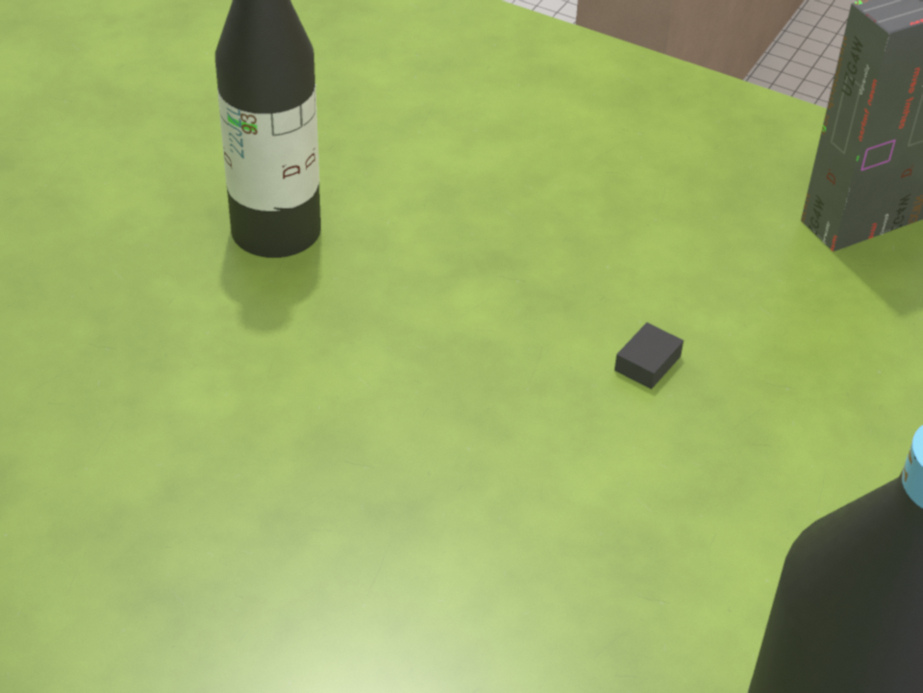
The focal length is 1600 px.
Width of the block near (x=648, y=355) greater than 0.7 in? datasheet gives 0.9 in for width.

Yes

